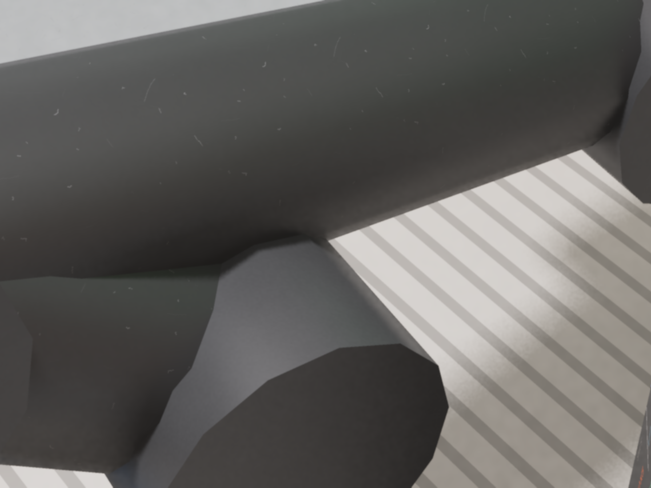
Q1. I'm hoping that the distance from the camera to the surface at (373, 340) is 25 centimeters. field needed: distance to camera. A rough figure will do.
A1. Approx. 32 centimeters.

